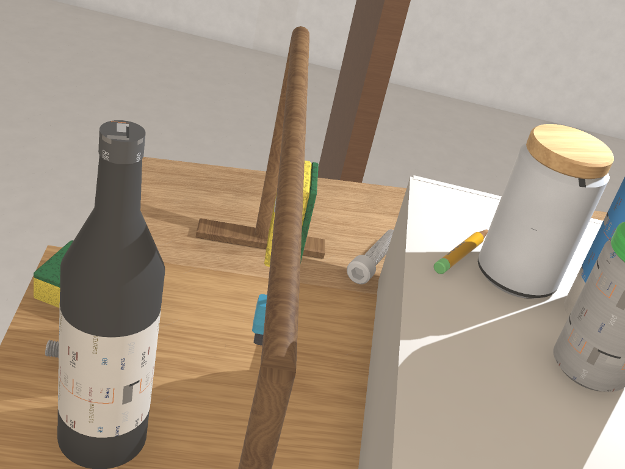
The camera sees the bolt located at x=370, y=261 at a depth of 93.5 cm.
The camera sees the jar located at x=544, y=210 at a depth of 66.6 cm.
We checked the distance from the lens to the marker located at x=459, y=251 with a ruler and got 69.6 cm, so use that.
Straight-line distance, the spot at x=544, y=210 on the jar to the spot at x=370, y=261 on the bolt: 28.4 cm.
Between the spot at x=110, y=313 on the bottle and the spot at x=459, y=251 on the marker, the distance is 32.1 cm.
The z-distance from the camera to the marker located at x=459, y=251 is 69.6 cm.
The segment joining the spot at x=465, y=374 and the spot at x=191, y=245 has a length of 40.2 cm.
